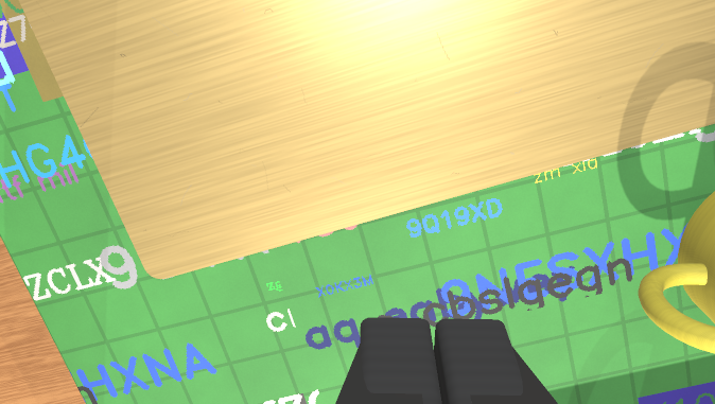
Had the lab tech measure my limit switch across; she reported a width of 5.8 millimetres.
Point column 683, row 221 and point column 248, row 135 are 211 millimetres apart.
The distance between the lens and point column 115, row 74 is 292 millimetres.
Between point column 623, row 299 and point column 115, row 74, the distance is 267 millimetres.
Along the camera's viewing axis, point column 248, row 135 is 299 millimetres out.
